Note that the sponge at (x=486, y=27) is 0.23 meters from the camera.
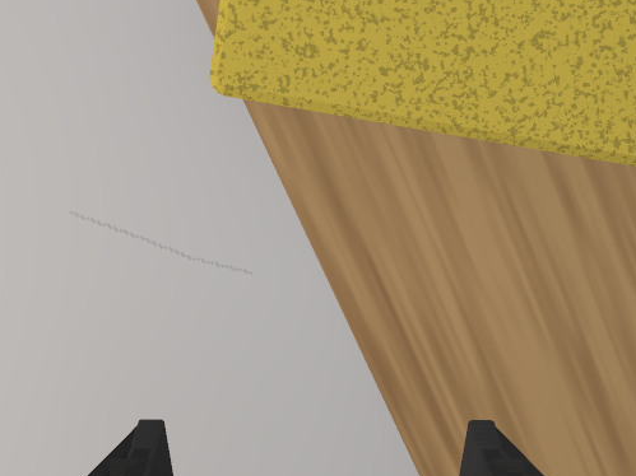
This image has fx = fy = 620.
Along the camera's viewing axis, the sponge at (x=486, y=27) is 0.23 meters out.
